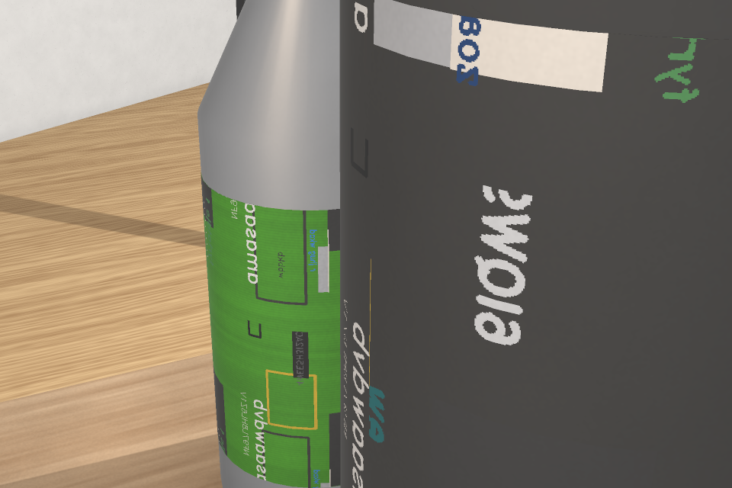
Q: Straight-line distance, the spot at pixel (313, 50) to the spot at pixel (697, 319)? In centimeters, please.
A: Roughly 12.4cm
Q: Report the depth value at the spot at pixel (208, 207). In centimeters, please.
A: Roughly 23.7cm
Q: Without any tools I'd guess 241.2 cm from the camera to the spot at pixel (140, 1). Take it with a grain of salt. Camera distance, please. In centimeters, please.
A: Roughly 360.6cm
